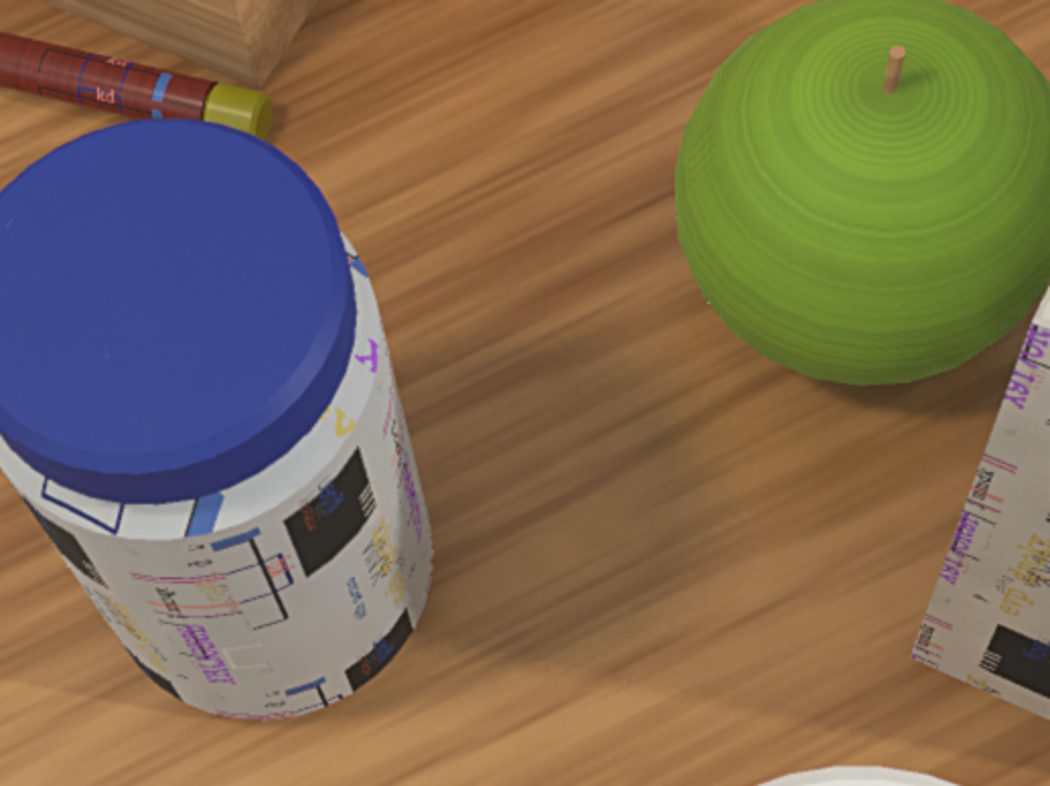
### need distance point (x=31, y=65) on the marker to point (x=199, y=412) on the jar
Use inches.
7 inches.

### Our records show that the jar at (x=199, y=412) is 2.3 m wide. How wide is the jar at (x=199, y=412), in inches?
That 2.3 m doesn't fit this picture. I'd estimate 2.3 inches.

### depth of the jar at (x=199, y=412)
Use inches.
11.2 inches.

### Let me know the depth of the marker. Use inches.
17.3 inches.

